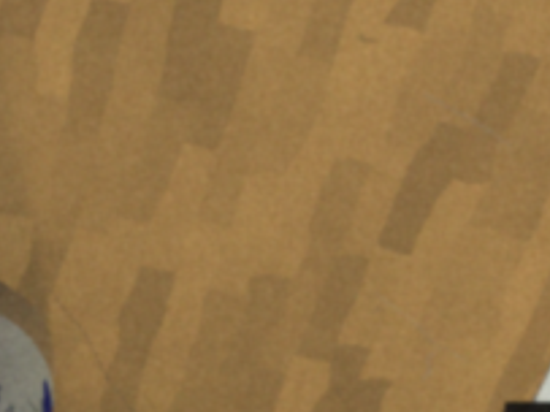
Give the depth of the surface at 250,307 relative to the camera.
9.6 inches
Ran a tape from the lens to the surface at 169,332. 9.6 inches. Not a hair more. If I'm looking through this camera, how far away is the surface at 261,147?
8.9 inches
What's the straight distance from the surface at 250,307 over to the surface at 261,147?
1.8 inches
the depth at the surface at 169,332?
9.6 inches
